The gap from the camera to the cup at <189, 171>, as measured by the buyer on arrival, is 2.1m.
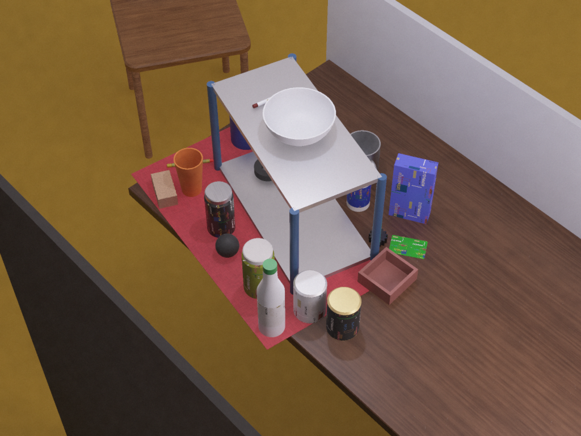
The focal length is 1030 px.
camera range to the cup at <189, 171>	2.1m
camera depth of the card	2.1m
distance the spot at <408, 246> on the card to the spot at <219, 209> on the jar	0.4m
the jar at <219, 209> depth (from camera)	2m
